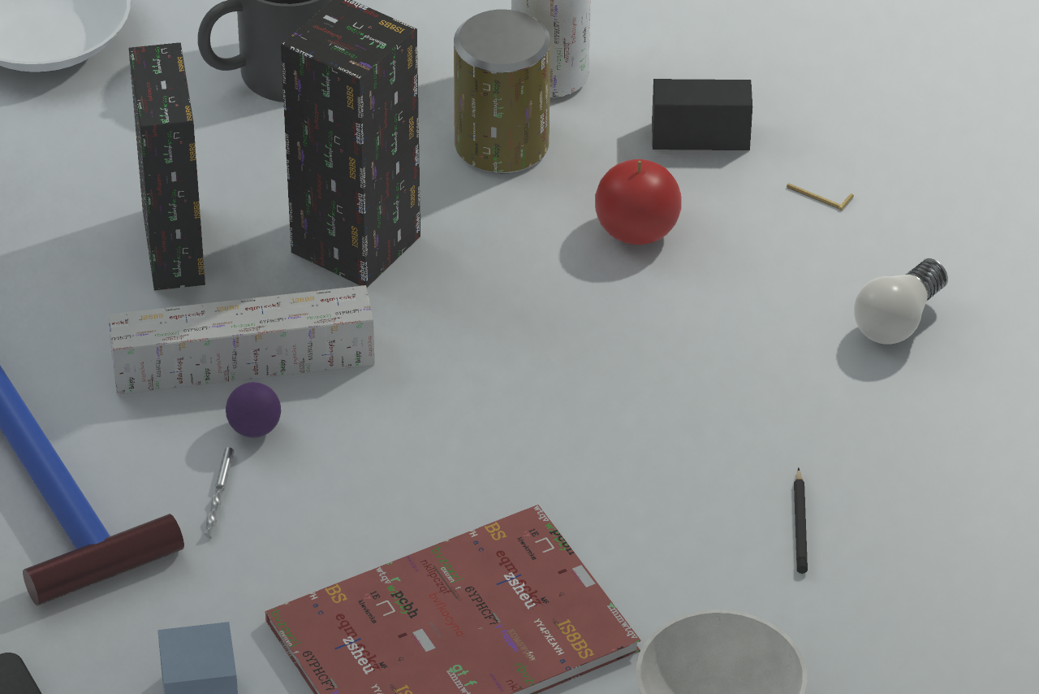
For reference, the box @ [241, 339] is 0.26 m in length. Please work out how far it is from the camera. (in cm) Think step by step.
True span ≈ 26.0 cm, as given
Edge pixels: (112, 354), (373, 324)
Span in the image = sqrt((373 - 112)^2 + (354 - 324)^2) = 263 px
Focal length ≈ 3750 px
Depth = focal length * true span / span in the image = 3750 * 26.0 / 263 = 370.7 cm
